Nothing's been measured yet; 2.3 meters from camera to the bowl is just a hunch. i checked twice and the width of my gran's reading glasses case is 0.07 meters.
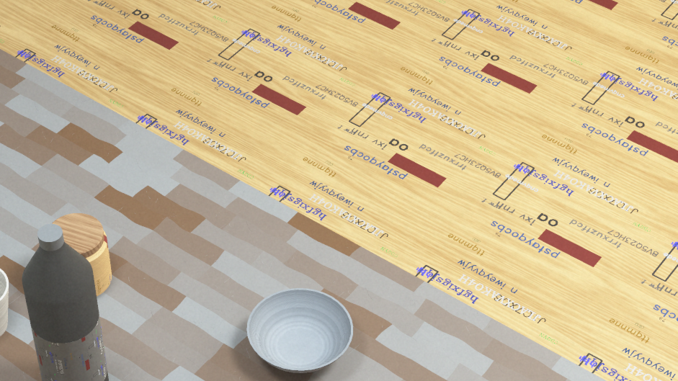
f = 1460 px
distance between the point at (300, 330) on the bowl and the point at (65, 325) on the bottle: 0.37 meters
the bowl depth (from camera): 2.04 meters
